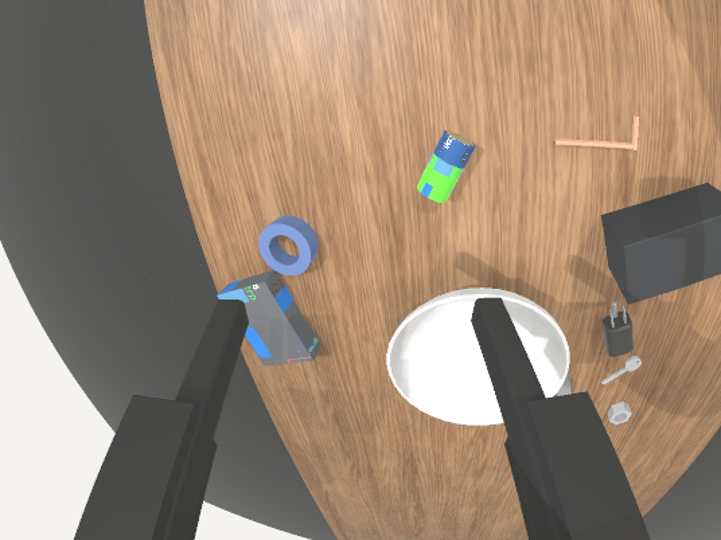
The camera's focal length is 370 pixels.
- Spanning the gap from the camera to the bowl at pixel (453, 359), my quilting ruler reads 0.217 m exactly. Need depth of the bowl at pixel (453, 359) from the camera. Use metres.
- 0.217 m.
